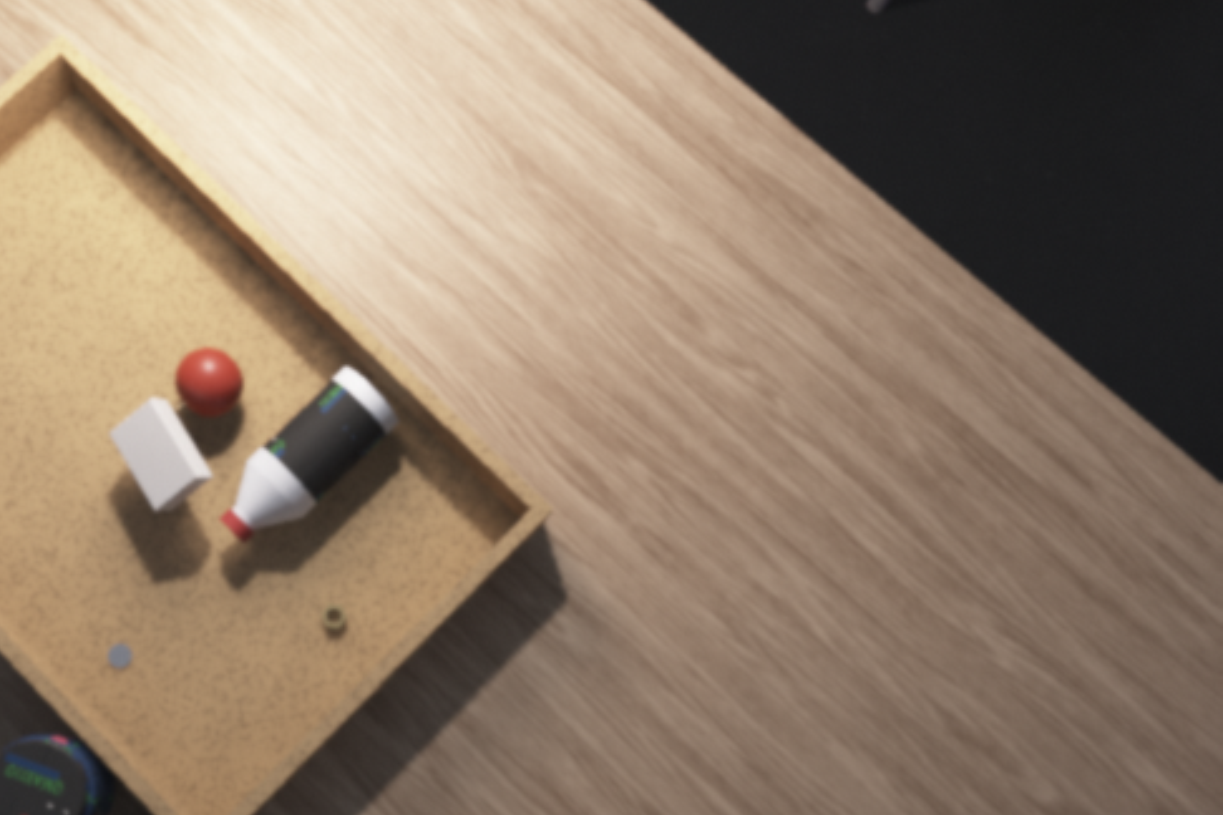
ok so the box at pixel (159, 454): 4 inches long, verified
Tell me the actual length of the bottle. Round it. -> Approx. 8 inches.
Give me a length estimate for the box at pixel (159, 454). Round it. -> 4 inches.
